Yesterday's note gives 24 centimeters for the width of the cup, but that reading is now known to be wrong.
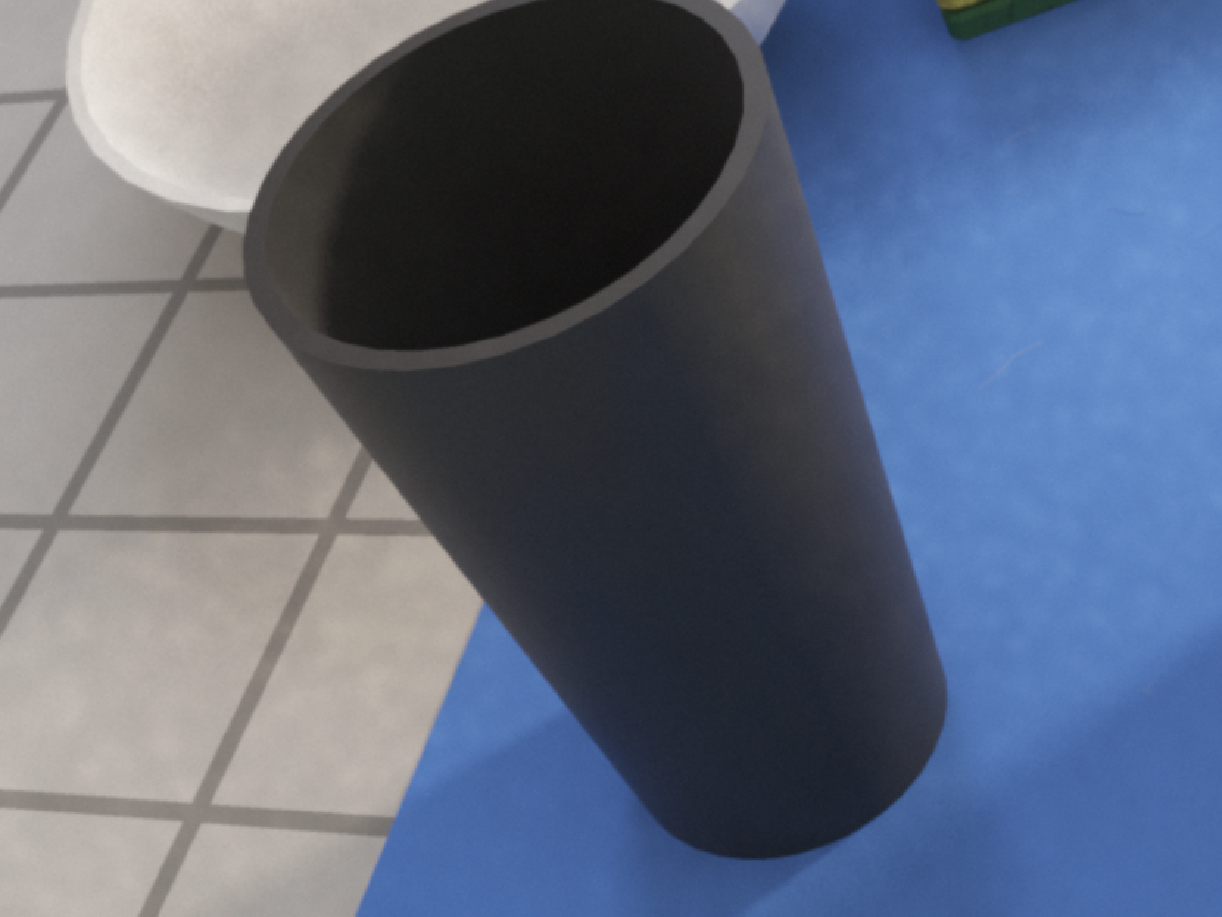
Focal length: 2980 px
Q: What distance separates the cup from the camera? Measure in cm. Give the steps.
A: True span ≈ 5.8 cm
Opposite edges: (403, 497), (852, 365)
Span in the image = √((852 - 403)² + (497 - 365)²) = 468 px
Depth = focal length · true span / span in the image = 2980 · 5.8 / 468 = 36.9 cm
